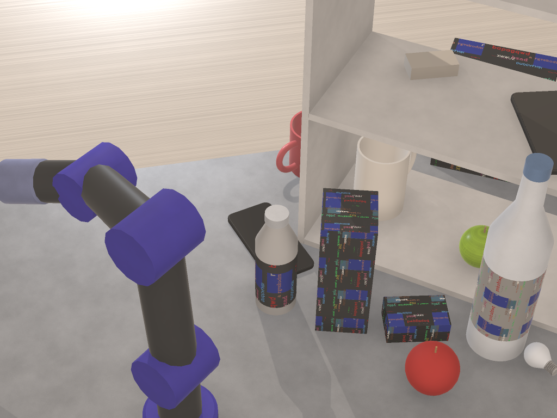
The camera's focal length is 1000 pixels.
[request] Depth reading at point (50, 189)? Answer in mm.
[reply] 1181 mm
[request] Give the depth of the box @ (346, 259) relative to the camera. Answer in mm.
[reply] 1208 mm
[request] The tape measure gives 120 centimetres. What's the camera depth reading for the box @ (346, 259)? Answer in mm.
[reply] 1200 mm
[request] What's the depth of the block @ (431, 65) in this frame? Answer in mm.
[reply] 1298 mm
